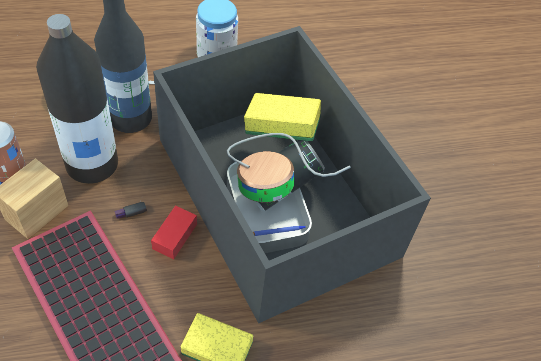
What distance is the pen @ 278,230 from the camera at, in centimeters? about 107 cm
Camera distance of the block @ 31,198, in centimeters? about 101.7 cm
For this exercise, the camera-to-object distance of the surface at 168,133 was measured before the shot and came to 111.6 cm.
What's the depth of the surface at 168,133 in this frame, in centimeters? 111.6 cm
